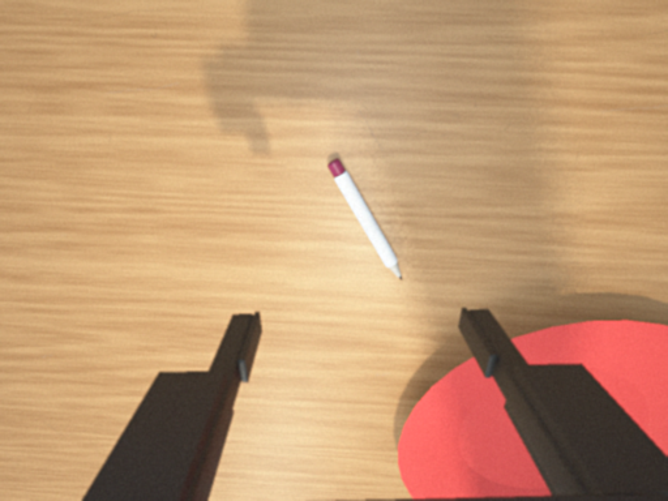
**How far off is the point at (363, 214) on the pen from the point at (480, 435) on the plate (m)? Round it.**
0.23m

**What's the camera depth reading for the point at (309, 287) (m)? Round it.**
0.24m

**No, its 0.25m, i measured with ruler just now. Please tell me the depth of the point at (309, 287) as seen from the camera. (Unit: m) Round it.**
0.25m

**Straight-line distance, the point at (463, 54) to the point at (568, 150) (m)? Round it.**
0.09m

